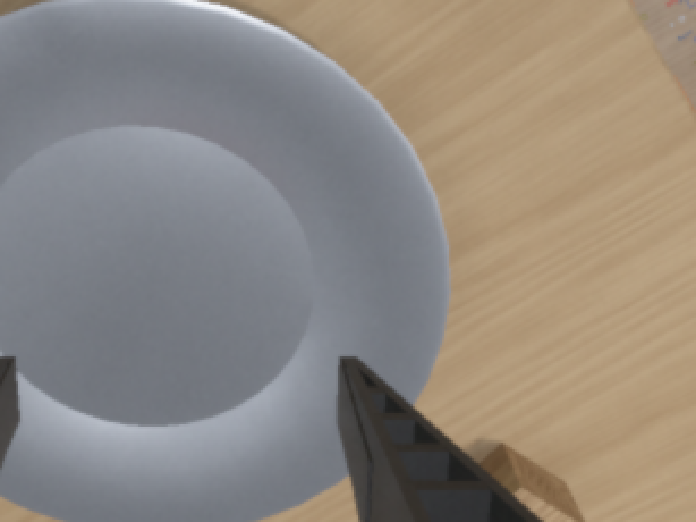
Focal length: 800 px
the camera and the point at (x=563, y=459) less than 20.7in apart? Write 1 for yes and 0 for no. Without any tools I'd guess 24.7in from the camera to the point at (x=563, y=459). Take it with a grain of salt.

1

